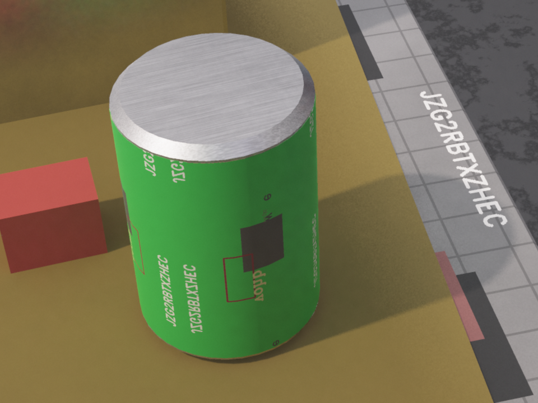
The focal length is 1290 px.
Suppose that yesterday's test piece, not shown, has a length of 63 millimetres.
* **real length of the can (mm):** 126
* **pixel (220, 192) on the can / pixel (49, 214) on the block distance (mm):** 117
